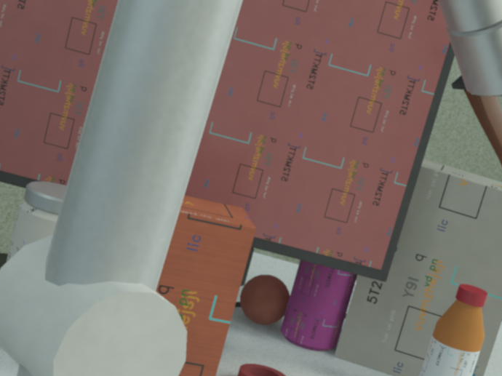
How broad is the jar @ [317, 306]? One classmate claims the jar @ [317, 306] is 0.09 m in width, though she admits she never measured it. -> 0.06 m
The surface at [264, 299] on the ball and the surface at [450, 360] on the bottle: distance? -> 0.25 m
